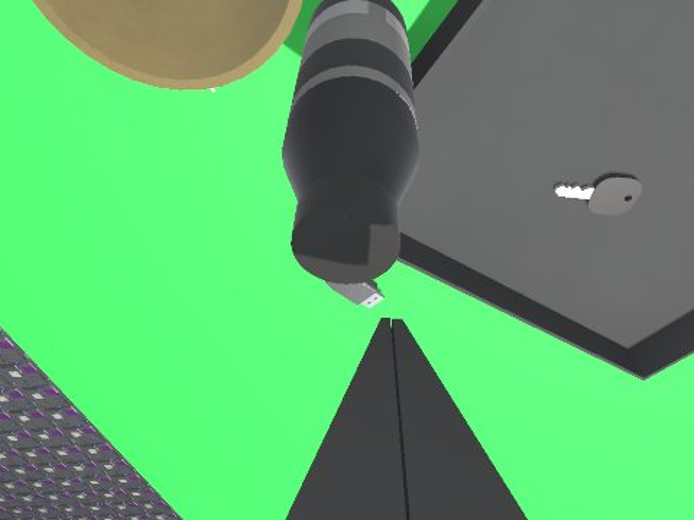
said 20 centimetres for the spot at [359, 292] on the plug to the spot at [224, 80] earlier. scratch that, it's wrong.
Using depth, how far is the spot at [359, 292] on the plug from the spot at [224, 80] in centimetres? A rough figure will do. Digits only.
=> 23
